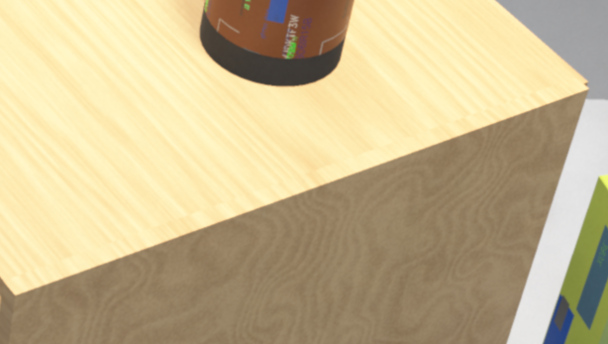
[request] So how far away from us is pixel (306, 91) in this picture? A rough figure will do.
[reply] 38 inches.
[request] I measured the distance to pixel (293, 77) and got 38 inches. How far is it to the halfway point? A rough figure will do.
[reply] 19 inches.
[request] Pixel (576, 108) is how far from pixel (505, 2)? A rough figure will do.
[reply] 78 inches.
